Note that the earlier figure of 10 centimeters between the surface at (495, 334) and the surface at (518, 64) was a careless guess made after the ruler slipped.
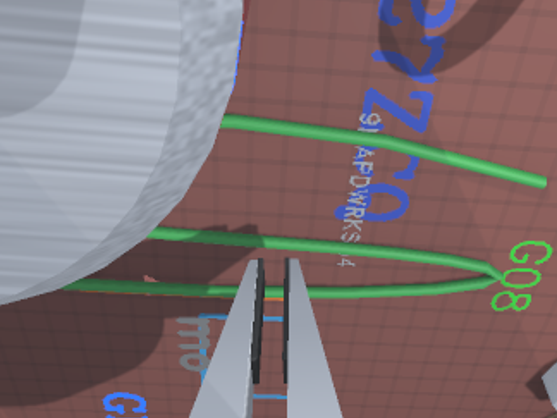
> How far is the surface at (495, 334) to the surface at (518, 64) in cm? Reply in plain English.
Taking depth into account, the surface at (495, 334) and the surface at (518, 64) are 11.6 centimeters apart.
